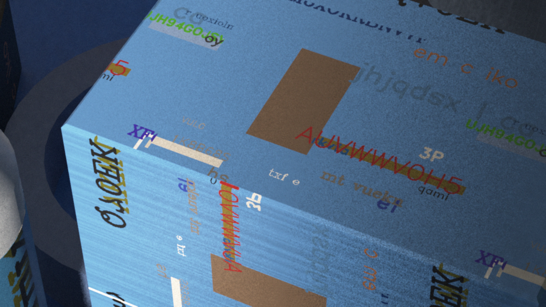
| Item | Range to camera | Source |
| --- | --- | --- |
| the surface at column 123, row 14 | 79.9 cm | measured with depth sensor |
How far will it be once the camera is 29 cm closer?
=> 50.9 cm
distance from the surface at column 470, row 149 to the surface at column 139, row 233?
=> 9.9 cm
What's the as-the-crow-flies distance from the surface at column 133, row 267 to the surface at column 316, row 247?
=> 7.3 cm
